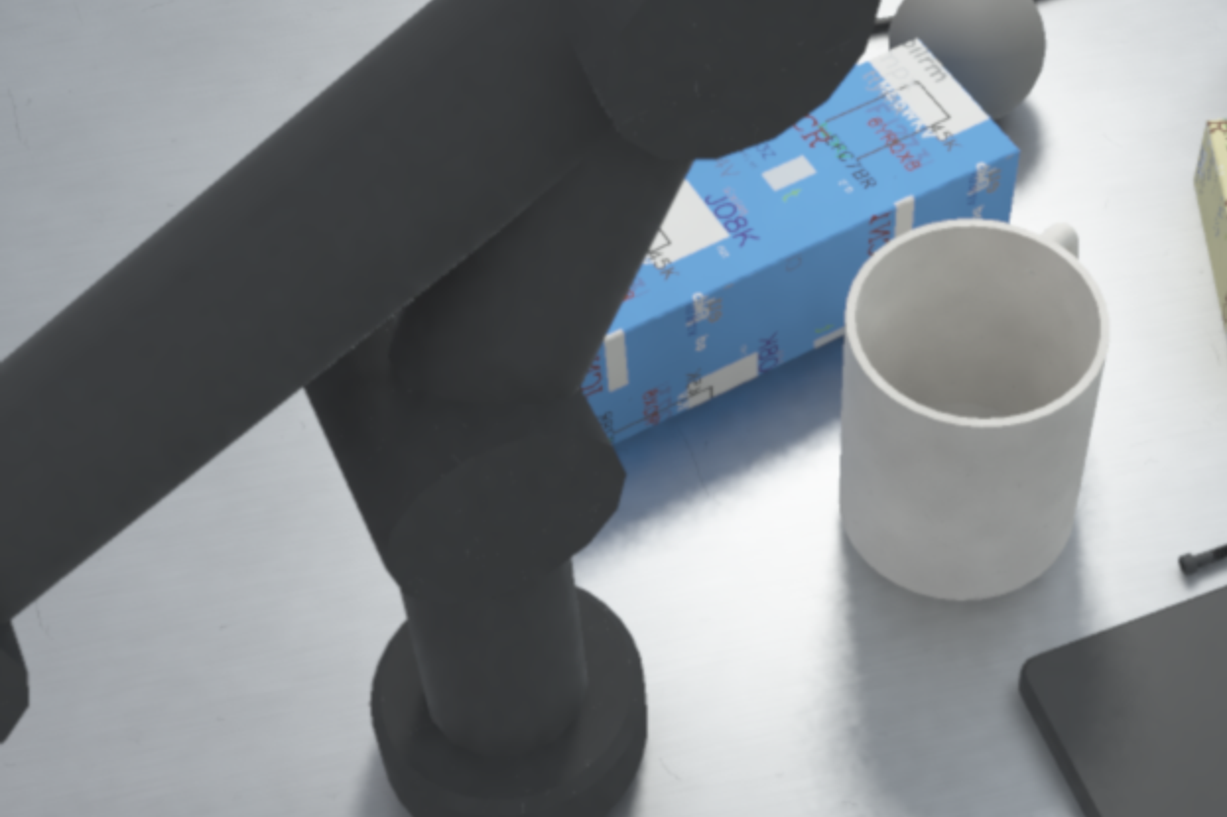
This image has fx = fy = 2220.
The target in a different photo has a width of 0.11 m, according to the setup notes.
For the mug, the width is 0.09 m.
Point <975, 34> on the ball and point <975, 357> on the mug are 0.15 m apart.
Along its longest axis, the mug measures 0.14 m.
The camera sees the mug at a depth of 0.83 m.
